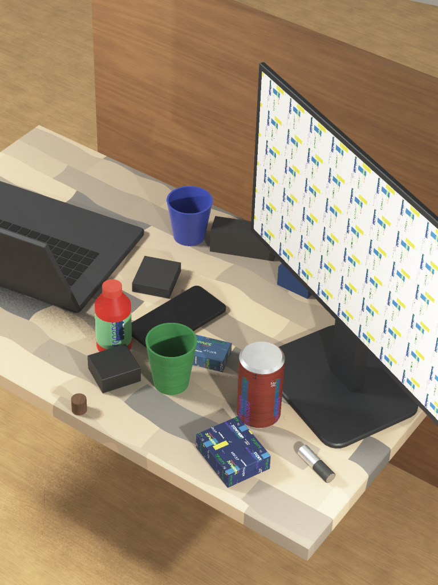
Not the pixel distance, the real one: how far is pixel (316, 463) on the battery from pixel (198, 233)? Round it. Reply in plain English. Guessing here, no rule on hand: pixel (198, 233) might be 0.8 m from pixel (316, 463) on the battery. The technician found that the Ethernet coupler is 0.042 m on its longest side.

Pixel (316, 463) on the battery and pixel (198, 233) are 0.5 m apart.

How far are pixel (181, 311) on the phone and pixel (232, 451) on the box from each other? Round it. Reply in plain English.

Measured in 3D, the distance from pixel (181, 311) on the phone to pixel (232, 451) on the box is 0.3 m.

